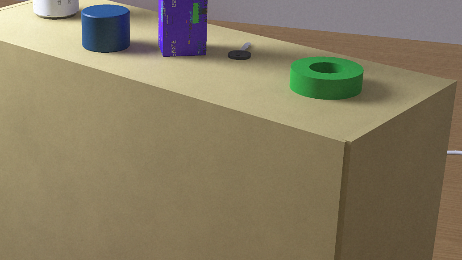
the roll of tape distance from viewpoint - 0.831 m
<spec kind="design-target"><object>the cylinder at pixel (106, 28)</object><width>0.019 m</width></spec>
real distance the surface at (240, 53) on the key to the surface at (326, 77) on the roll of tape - 0.138 m
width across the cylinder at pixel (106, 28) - 0.049 m
